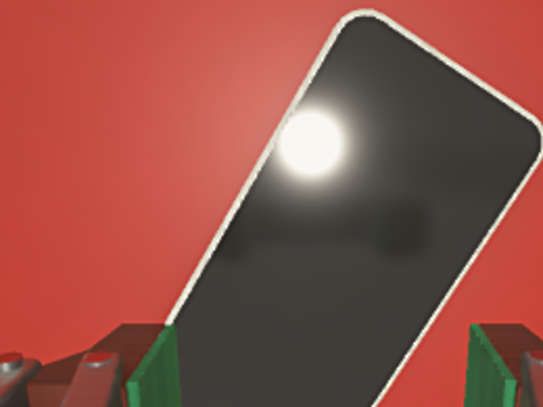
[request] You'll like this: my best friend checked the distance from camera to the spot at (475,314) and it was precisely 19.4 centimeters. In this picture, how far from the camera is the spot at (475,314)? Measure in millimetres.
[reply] 194 millimetres
